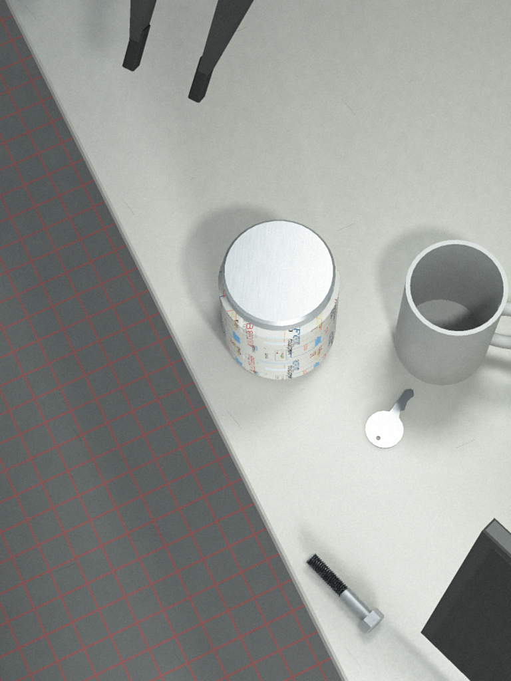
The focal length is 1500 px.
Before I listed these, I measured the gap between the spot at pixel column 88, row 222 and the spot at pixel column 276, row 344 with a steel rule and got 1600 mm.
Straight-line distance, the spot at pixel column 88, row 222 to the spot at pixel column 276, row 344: 1600 mm.
